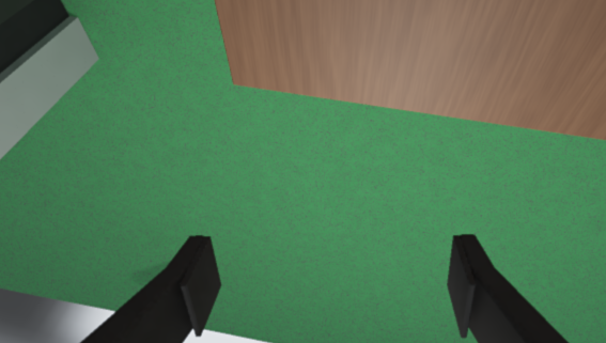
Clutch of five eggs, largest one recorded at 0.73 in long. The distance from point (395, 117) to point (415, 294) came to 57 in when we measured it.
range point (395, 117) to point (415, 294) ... 57 in
